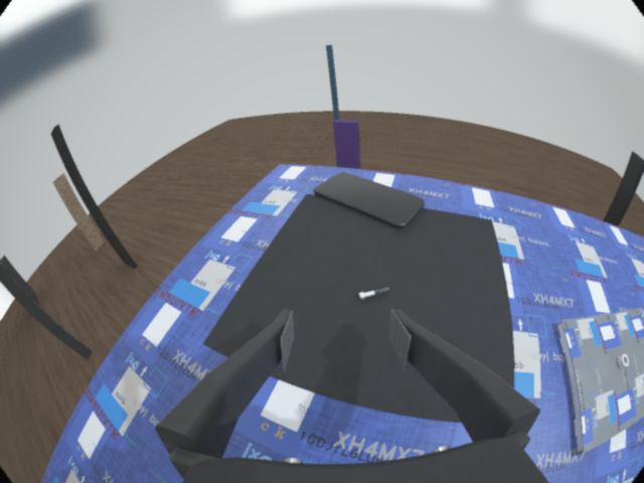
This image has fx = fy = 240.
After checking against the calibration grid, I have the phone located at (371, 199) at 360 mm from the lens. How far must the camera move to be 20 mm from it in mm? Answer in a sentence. Going by the figure you gave, it's 340 mm.
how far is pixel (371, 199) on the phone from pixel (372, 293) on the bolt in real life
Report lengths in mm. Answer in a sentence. The direct distance between pixel (372, 293) on the bolt and pixel (371, 199) on the phone works out to 167 mm.
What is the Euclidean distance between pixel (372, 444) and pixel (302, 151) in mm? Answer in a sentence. Measured in 3D, the distance from pixel (372, 444) to pixel (302, 151) is 3412 mm.
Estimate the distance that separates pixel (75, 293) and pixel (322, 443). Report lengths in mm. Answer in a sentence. A string stretched from pixel (75, 293) to pixel (322, 443) would measure 3085 mm.
